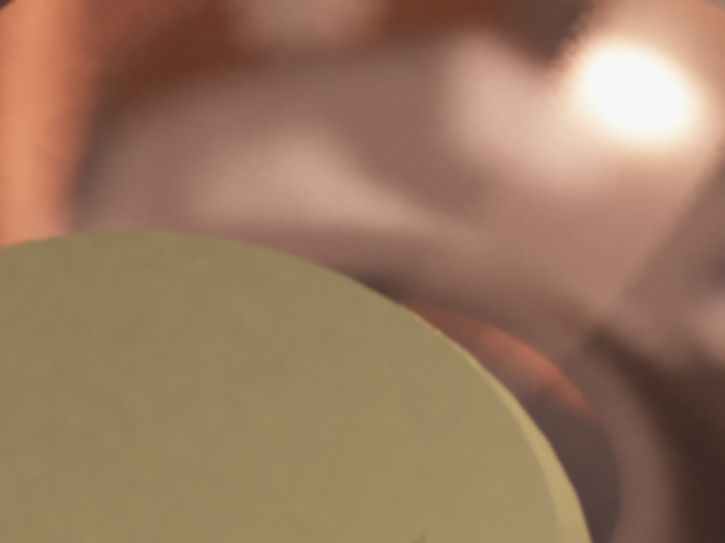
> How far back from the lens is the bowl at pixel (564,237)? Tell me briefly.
14.6 inches from the camera.
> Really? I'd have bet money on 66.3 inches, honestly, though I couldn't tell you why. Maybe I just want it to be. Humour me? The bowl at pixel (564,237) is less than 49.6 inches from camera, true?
Yes.
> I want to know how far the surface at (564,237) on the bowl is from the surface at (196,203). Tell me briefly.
Somewhere around 2.4 inches.
